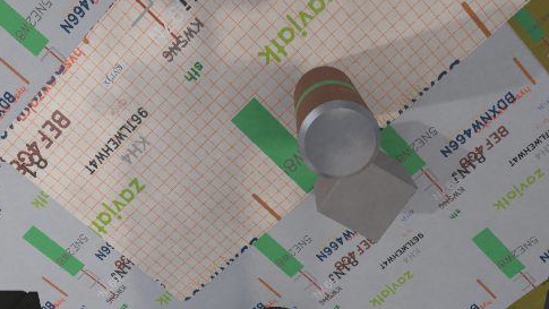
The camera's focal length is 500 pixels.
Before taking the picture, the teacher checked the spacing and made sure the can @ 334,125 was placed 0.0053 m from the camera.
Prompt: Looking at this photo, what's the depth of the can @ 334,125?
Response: 0.0053 m can't be right. It looks like about 0.313 m.

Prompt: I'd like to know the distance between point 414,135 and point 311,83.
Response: 0.128 m

